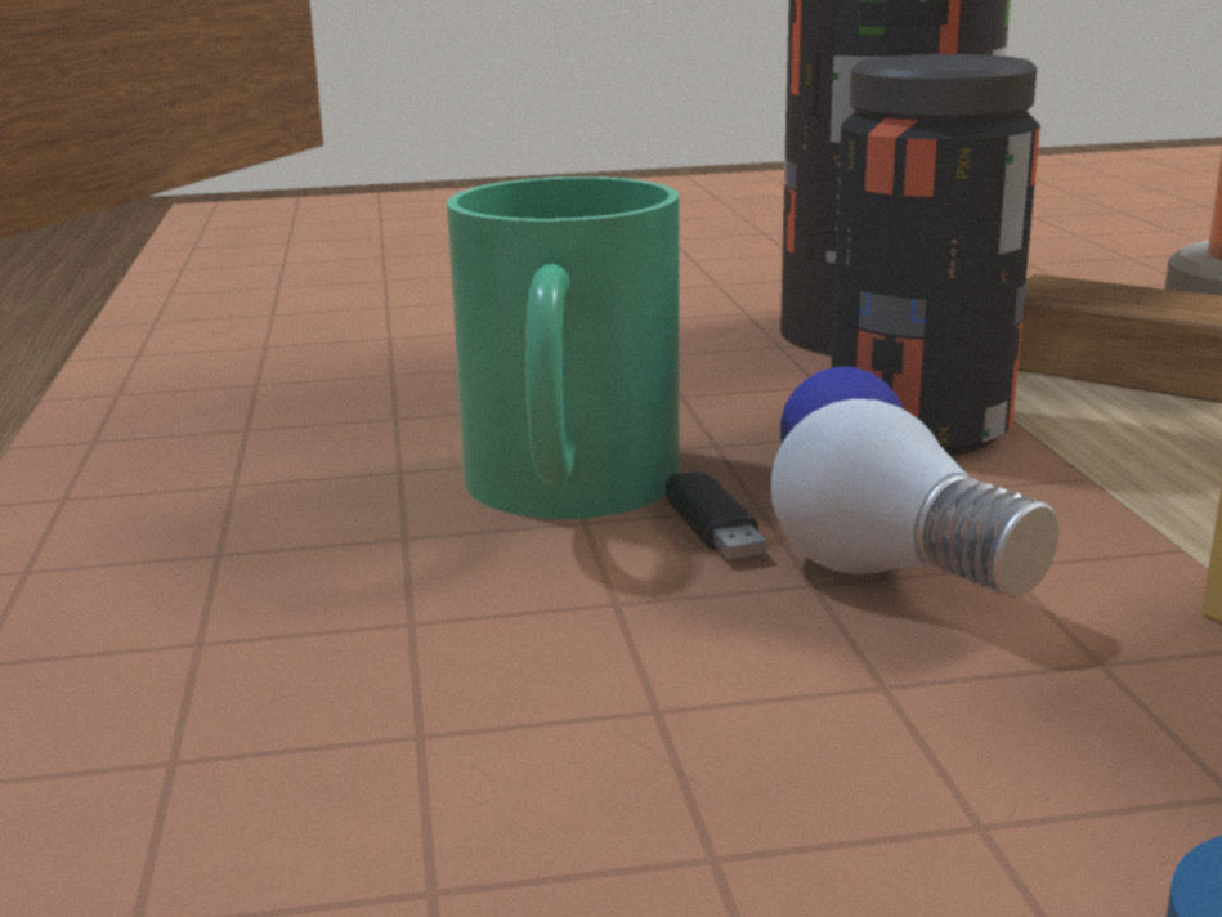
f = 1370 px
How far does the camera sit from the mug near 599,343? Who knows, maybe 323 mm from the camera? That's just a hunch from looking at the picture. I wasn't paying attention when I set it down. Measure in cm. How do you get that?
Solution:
Real span ≈ 7.0 cm
Edges: (456, 349), (679, 346)
Apparent span = sqrt((679 - 456)^2 + (349 - 346)^2) = 223 px
Depth = focal length * real span / apparent span = 1370 * 7.0 / 223 = 43.0 cm
